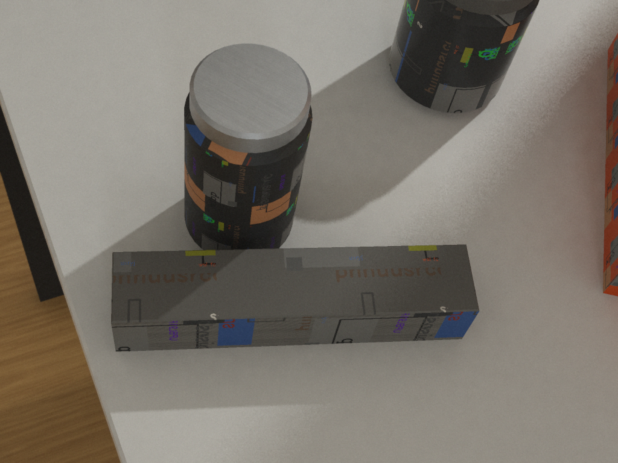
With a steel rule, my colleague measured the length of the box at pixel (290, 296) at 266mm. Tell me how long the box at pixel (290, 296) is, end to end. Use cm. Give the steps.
True size = 26.6 cm, as given
So the length is 26.6 cm.
